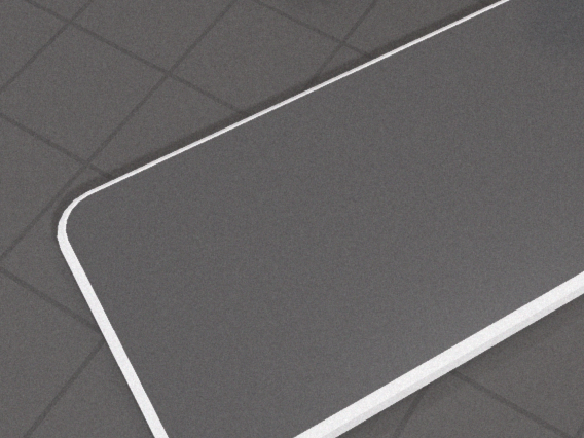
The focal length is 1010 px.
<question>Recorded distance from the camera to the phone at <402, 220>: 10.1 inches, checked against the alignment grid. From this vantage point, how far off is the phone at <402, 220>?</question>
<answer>The camera is 10.1 inches from the phone at <402, 220>.</answer>
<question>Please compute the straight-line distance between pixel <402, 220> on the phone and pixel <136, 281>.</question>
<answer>Straight line: 2.7 inches.</answer>
